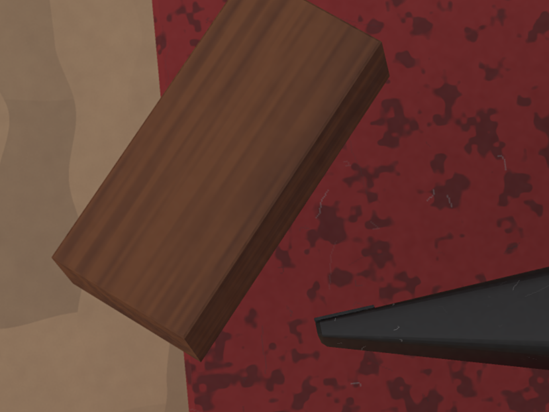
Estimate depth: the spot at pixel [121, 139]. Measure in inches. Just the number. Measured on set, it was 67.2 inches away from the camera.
67.2
